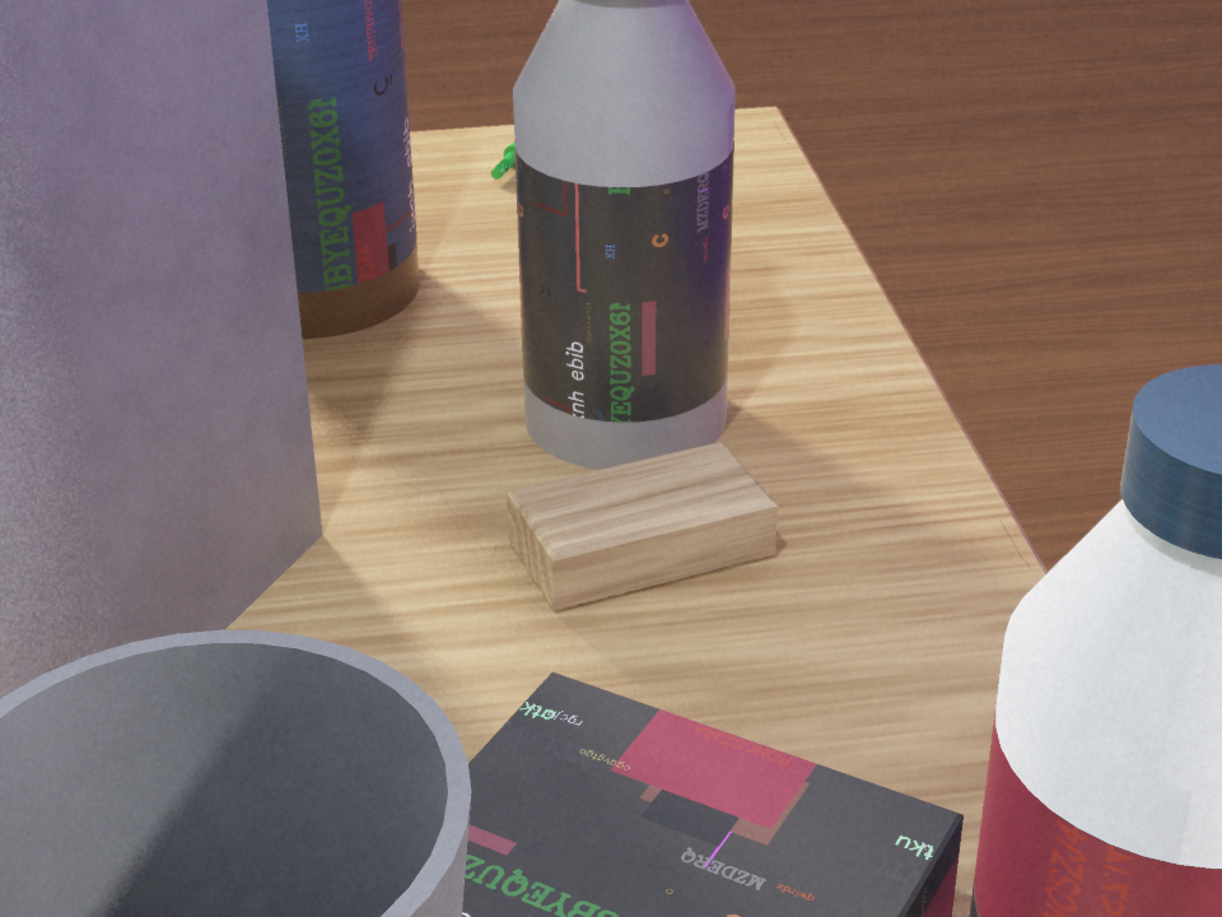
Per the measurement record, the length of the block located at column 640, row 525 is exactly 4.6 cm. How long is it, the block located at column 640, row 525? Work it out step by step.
True size = 4.6 cm (from the question)
No estimate is needed, so the answer is 4.6 cm.
